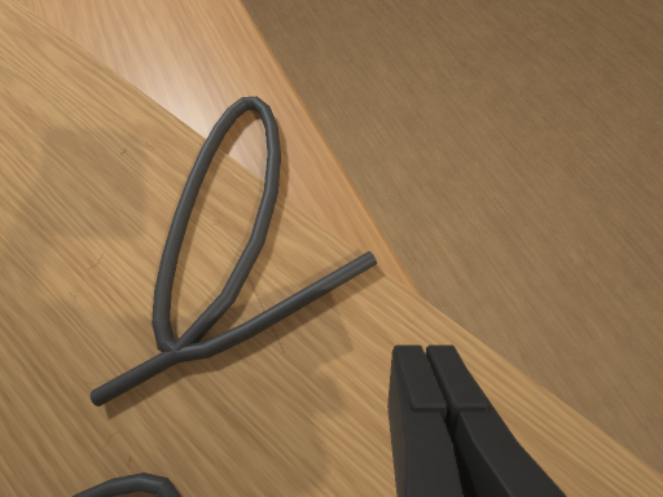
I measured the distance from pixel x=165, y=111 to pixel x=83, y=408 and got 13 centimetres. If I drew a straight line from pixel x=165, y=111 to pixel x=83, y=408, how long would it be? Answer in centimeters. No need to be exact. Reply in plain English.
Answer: Measured point to point, pixel x=165, y=111 and pixel x=83, y=408 are 13 centimetres apart.
